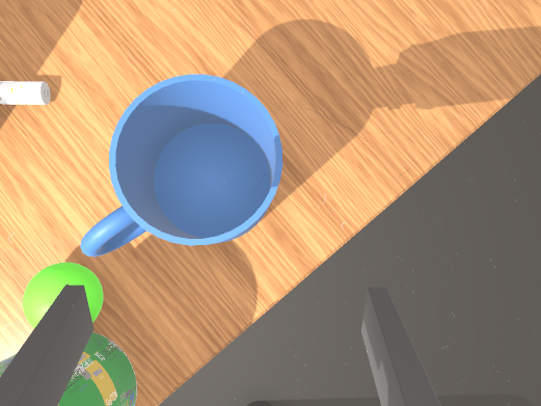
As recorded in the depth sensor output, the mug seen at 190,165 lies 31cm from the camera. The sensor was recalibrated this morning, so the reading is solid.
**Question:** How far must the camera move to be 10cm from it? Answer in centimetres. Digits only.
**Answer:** 21

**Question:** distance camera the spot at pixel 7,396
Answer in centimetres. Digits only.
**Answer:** 10

